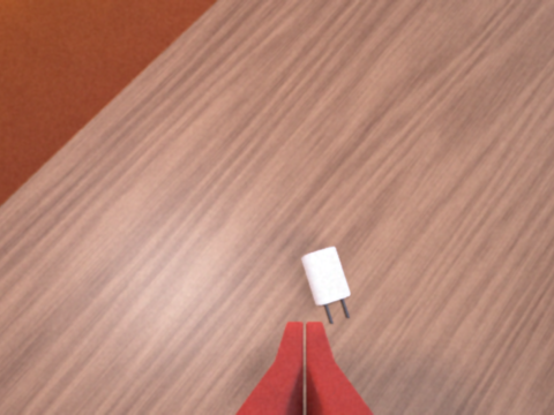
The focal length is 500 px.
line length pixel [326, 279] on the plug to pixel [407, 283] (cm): 7
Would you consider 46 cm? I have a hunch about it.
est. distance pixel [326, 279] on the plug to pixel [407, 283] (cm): 7
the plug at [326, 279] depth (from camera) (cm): 35
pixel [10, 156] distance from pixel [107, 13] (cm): 31
